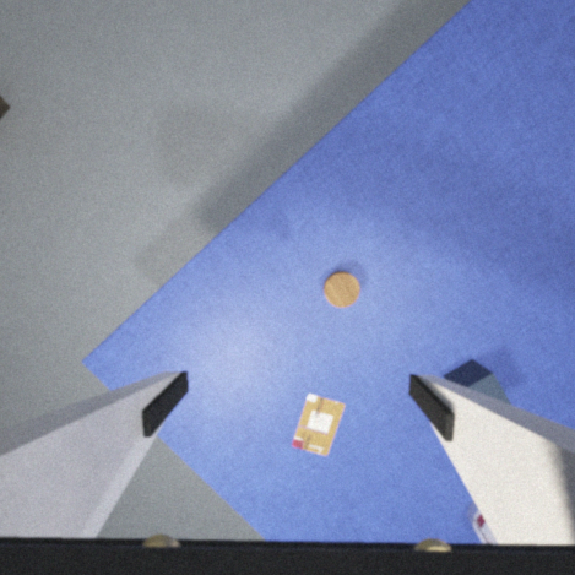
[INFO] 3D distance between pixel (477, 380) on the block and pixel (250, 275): 306 mm
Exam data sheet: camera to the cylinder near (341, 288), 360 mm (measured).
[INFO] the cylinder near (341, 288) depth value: 360 mm
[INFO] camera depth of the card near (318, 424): 410 mm
